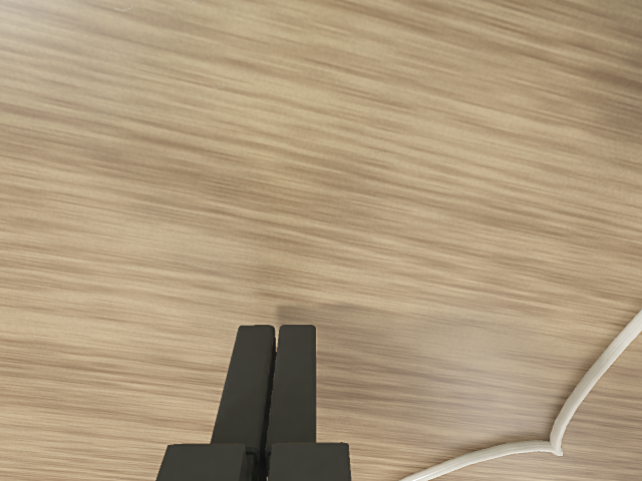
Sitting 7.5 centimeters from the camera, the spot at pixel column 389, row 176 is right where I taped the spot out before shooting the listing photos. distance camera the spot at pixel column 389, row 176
7.5 centimeters
